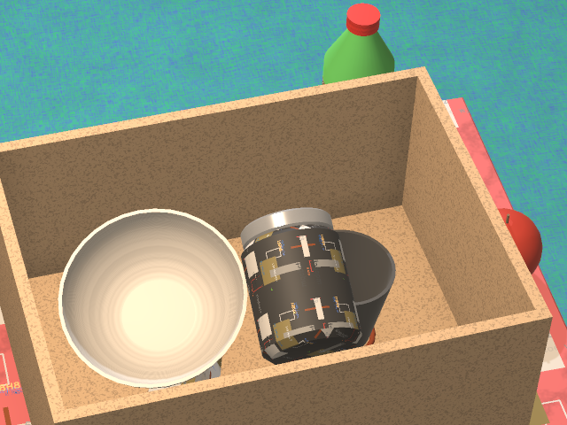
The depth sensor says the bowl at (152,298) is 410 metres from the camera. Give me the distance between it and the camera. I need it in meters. I think there's been a mix-up: it looks like 1.62 metres, not 410 metres.
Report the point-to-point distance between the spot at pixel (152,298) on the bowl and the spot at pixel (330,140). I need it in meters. ~0.24 metres
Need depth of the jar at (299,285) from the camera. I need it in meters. ~1.53 metres
